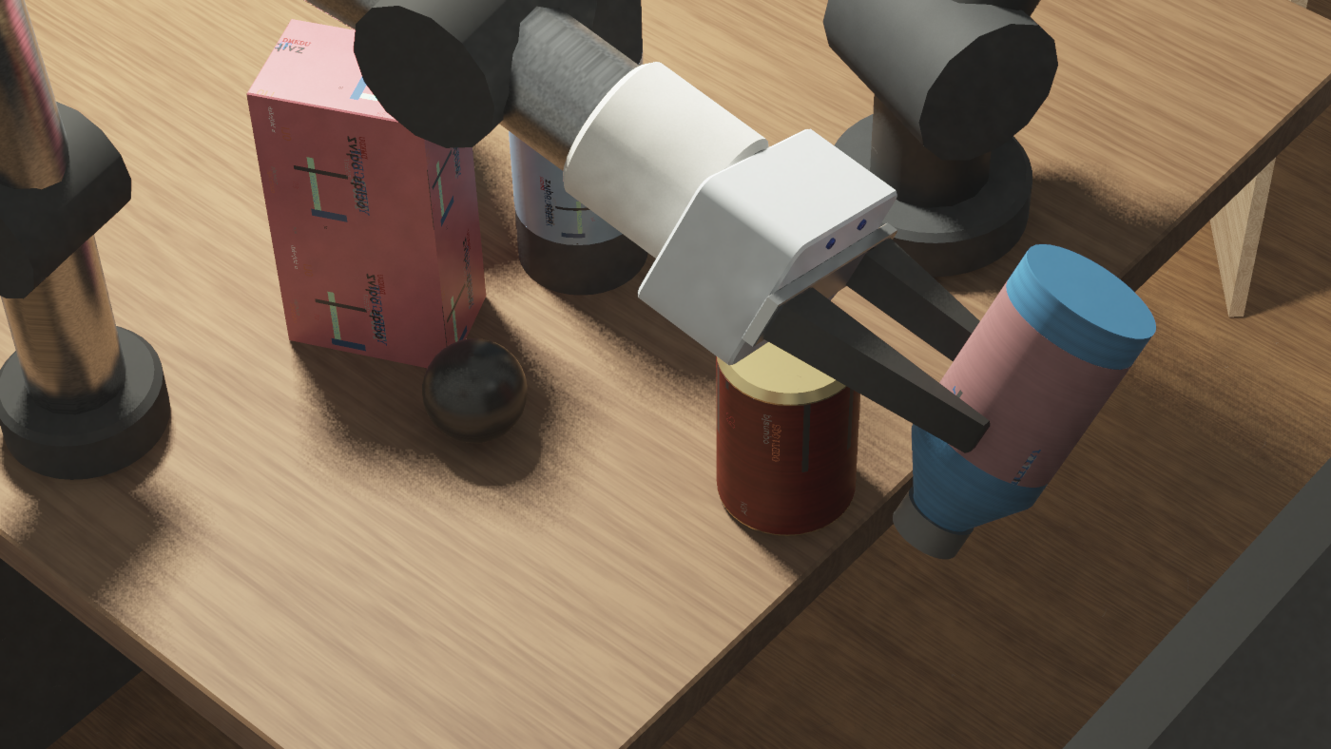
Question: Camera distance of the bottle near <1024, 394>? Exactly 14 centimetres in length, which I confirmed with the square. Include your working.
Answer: Real size ≈ 14.0 cm (from the question)
Opposite edges: (917, 549), (1105, 270)
Apparent size = √((1105 − 917)² + (549 − 270)²) = 336 px
Focal length ≈ 2660 px
Distance from the camera = focal length × real size / apparent size = 2660 × 14.0 / 336 = 110.8 cm
